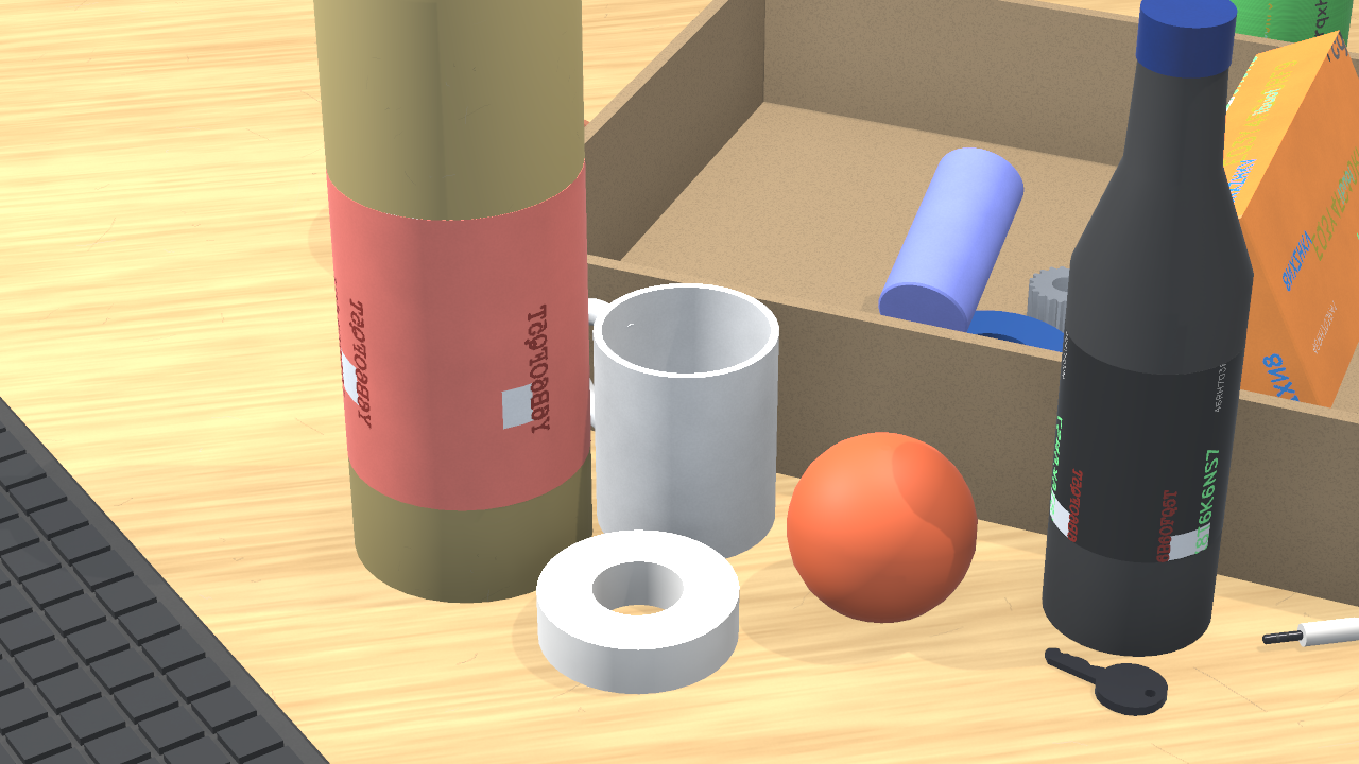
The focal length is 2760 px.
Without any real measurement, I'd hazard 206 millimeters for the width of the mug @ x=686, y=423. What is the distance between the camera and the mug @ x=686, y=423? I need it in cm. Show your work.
Actual size ≈ 6.7 cm
Edge pixels: (590, 421), (776, 421)
Apparent size = 776 − 590 = 186 px
Depth = focal length × actual size ÷ apparent size = 2760 × 6.7 ÷ 186 = 99.4 cm
